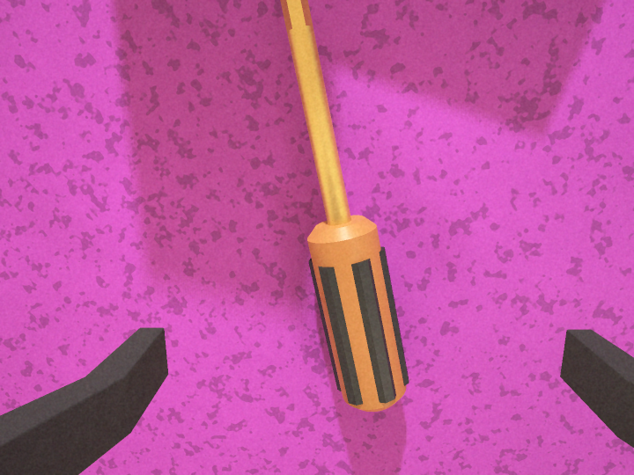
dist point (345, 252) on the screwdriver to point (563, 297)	7.7 cm.
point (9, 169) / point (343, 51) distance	11.1 cm.
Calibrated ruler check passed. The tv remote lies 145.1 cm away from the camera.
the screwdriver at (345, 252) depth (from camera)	12 cm.
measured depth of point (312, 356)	15.2 cm.
